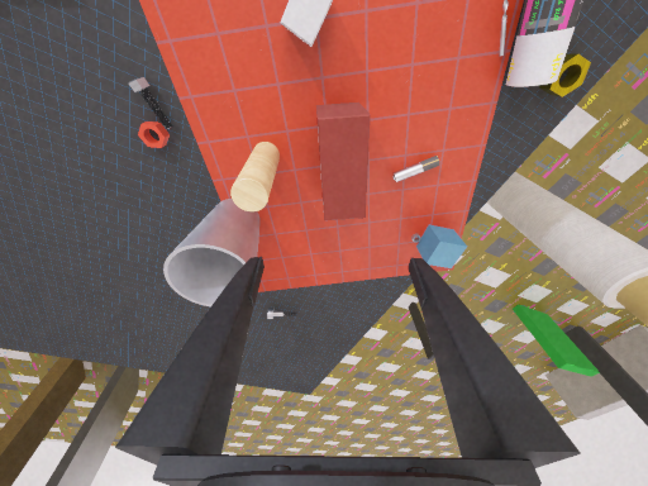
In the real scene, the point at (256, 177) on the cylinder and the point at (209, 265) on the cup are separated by 12.6cm, point to point.
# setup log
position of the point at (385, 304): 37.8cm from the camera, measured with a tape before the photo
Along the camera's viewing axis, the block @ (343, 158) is 19cm out.
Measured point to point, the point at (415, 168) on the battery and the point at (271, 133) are 13.8cm apart.
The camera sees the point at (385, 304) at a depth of 37.8cm.
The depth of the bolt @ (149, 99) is 20cm.
